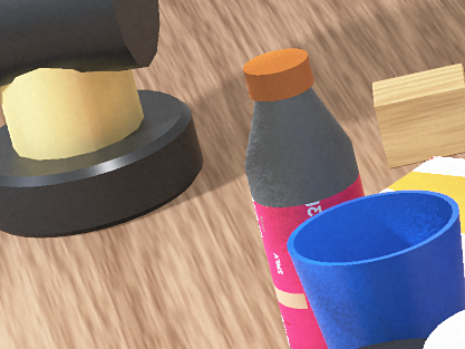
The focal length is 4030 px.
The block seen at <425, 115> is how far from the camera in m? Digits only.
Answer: 2.07
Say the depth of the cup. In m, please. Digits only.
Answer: 1.75
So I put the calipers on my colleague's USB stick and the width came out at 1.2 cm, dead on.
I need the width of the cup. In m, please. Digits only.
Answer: 0.07
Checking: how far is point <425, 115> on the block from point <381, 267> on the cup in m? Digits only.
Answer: 0.33
